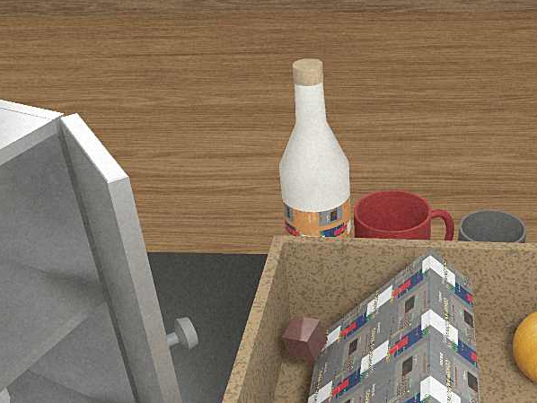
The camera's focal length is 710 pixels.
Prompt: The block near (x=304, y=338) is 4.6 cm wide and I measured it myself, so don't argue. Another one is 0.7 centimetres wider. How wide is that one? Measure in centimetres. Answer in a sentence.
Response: It works out to 5.3 centimetres.

